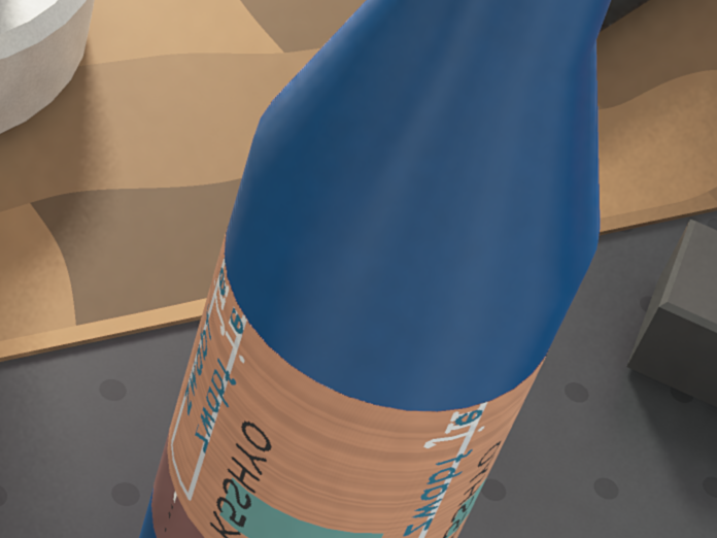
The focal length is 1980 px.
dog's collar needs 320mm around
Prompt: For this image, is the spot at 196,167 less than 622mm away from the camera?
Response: yes

